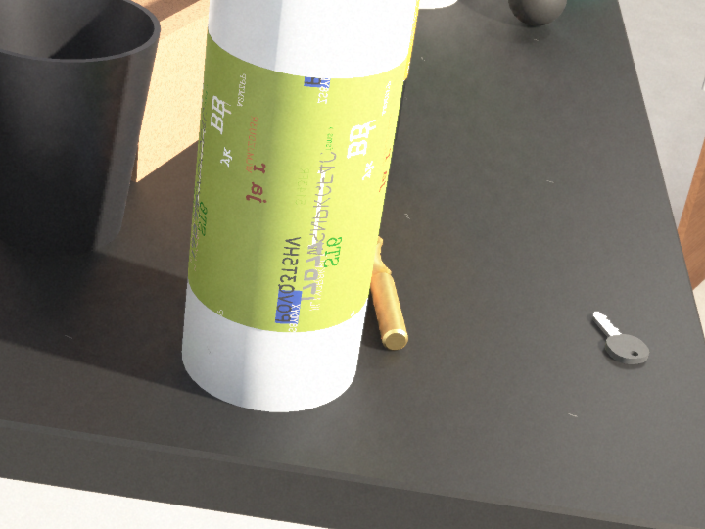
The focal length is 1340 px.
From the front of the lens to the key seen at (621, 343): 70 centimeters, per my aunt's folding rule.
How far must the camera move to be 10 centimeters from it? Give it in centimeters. 60 centimeters.
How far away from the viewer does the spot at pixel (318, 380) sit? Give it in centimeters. 61.8 centimeters.
